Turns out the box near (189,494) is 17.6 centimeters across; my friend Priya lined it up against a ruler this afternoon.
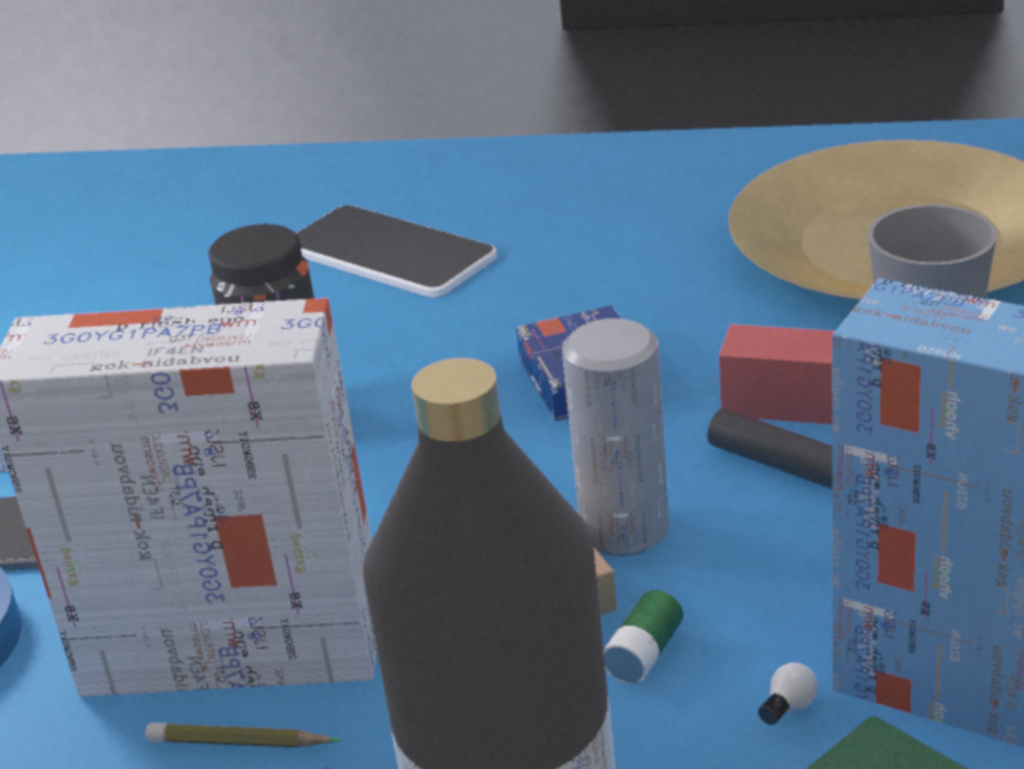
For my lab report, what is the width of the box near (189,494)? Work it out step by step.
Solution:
True span = 17.6 cm (your figure)
Answer: 17.6 cm
